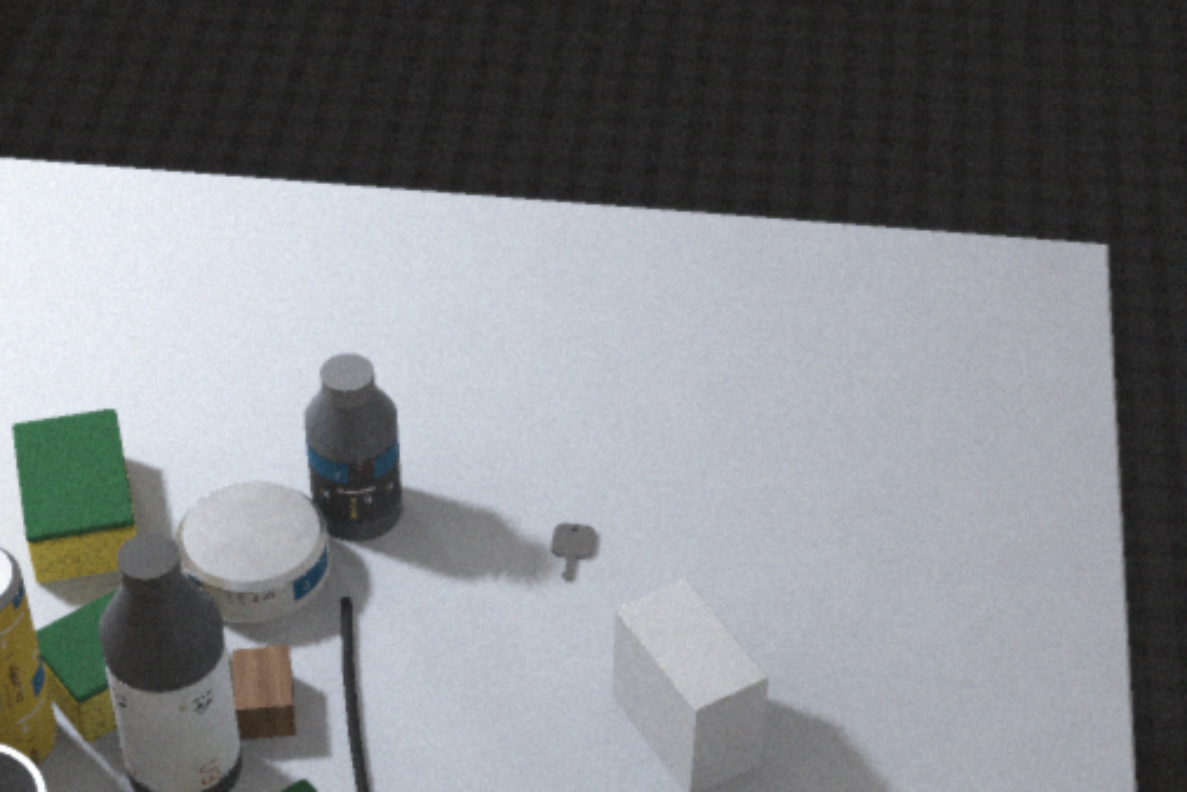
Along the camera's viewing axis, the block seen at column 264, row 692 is 131 centimetres out.
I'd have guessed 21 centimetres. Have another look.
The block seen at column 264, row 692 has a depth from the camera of 131 centimetres.
